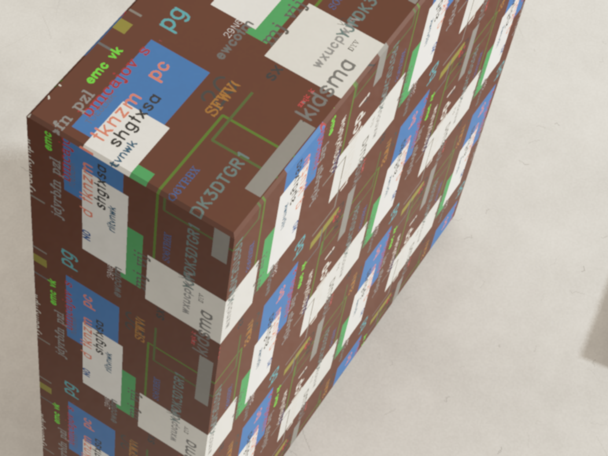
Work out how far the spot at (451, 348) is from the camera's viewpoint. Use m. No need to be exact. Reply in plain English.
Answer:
The distance between the lens and the spot at (451, 348) is 0.57 metres.
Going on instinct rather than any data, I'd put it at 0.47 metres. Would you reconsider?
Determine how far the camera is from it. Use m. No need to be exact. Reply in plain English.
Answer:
The spot at (451, 348) sits 0.57 metres from the camera.
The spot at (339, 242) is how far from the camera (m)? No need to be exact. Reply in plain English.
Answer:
The z-distance from the camera to the spot at (339, 242) is 0.44 metres.
